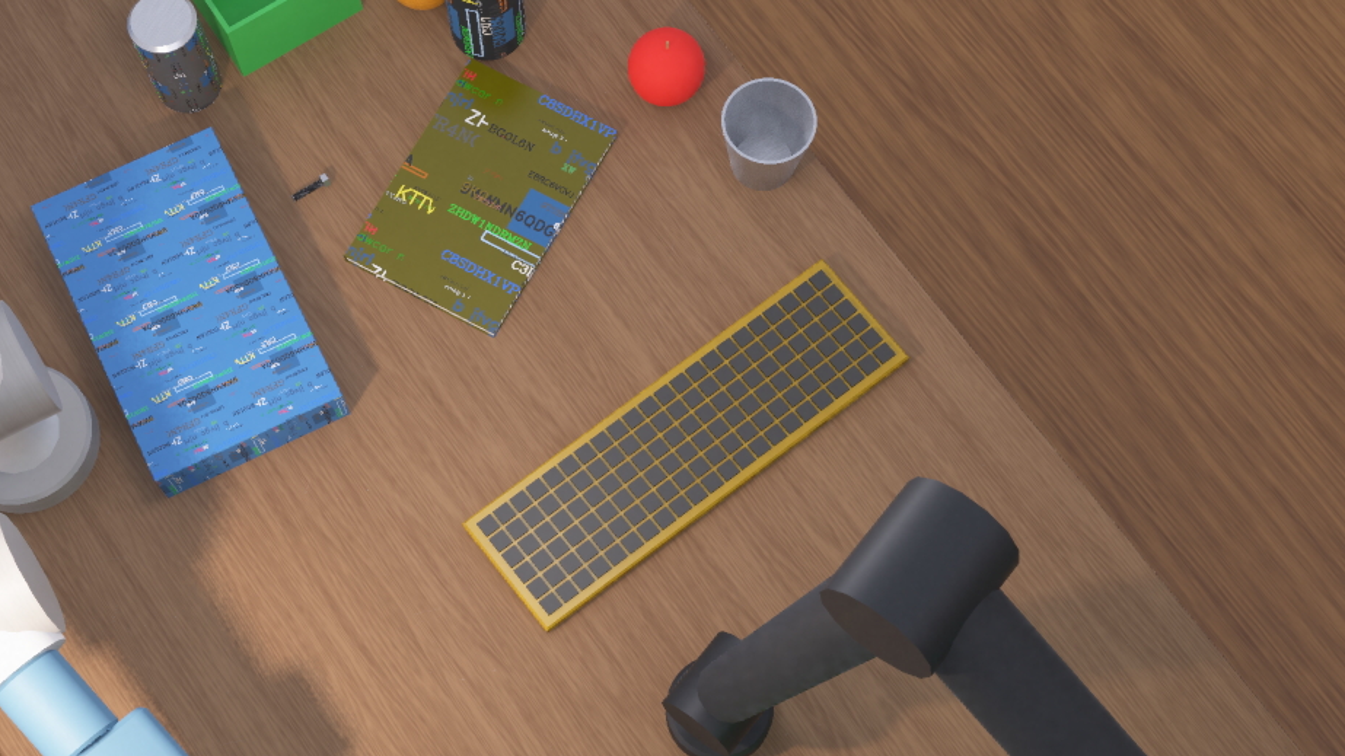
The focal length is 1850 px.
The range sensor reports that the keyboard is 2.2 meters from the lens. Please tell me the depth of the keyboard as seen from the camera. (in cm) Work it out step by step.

Depth ≈ 220.0 cm (as stated)
Answer: 220.0 cm
